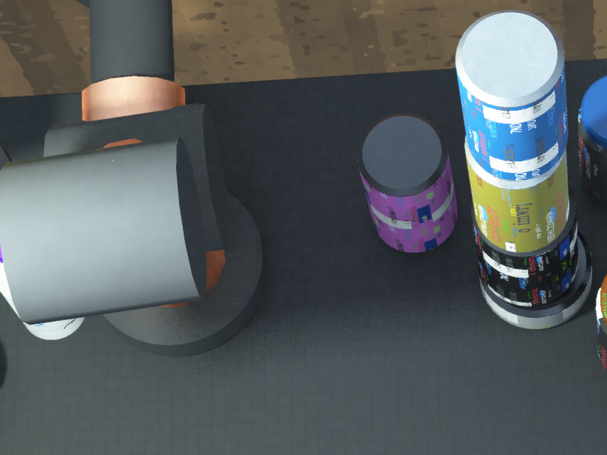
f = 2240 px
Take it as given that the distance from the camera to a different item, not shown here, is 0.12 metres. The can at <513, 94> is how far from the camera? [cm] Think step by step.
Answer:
Real size ~ 6.4 cm
Edges: (461, 99), (565, 90)
Size in pixels = sqrt((565 - 461)**2 + (99 - 90)**2) = 104 px
Depth = focal length * real size / size in pixels = 2240 * 6.4 / 104 = 137.8 cm
